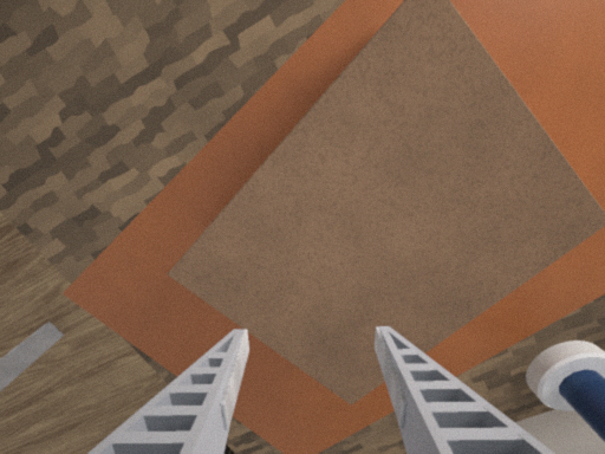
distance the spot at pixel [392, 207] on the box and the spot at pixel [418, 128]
Close to 4.9 centimetres.

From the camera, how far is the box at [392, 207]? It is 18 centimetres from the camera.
It's 18 centimetres, as stated.

